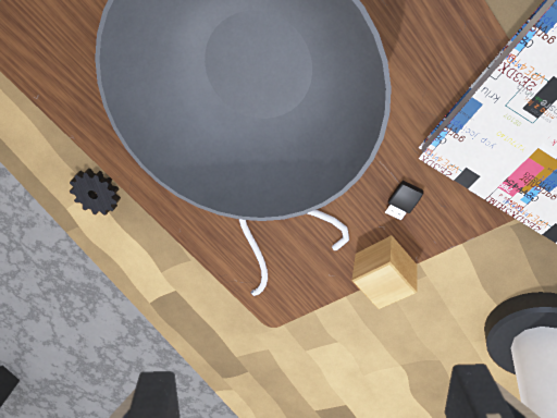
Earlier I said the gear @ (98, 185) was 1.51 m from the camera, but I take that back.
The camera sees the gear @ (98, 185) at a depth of 0.475 m.
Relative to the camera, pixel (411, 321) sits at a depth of 0.501 m.
